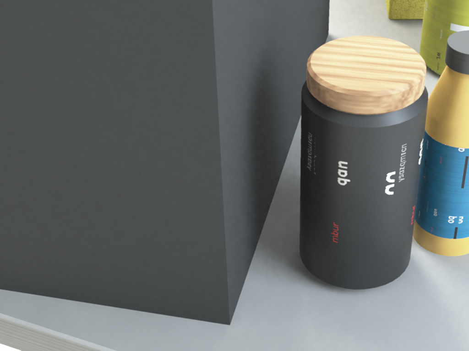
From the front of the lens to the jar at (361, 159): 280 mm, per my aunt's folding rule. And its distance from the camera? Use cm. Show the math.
Distance = 28.0 cm (from the question)
Answer: 28.0 cm
